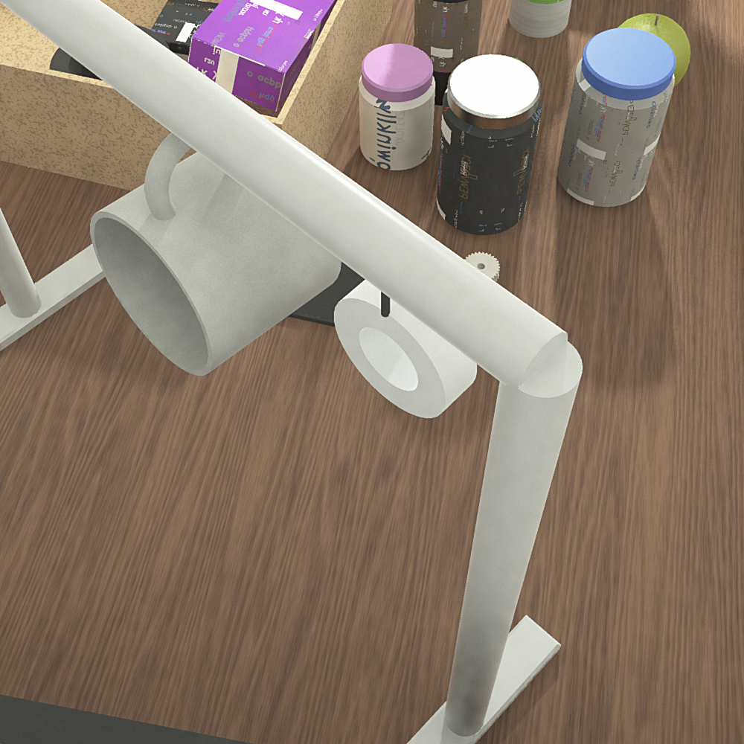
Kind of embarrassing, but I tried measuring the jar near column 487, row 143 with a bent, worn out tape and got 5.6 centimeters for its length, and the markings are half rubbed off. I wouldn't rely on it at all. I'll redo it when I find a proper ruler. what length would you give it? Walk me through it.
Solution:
Distance ≈ 86.4 cm
Edge pixels: (484, 234), (495, 55)
Apparent size = √((495 − 484)² + (234 − 55)²) = 179 px
Focal length ≈ 1060 px
Physical size = distance × apparent size / focal length = 86.4 × 179 / 1060 = 14.6 cm
